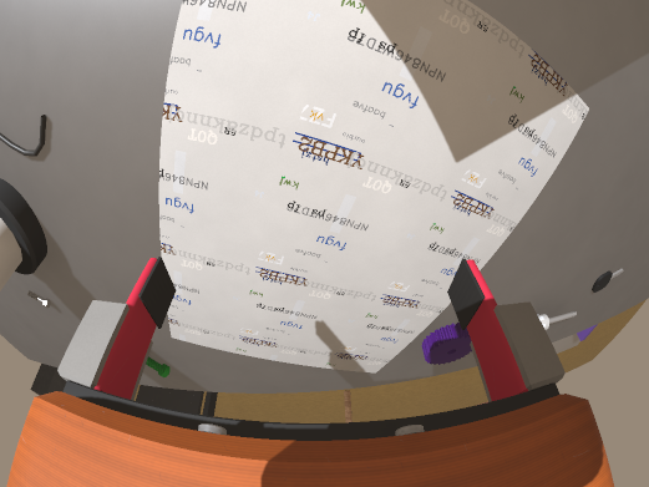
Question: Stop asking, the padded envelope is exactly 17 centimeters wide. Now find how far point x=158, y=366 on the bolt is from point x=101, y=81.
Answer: Looks like 28.5 centimeters.

